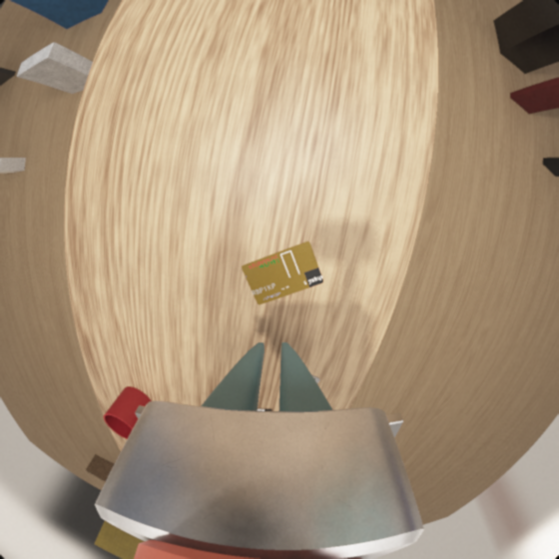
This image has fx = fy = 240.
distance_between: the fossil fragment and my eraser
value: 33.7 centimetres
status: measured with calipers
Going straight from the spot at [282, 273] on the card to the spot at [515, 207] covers 133.8 centimetres.
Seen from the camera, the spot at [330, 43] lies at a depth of 19.3 centimetres.
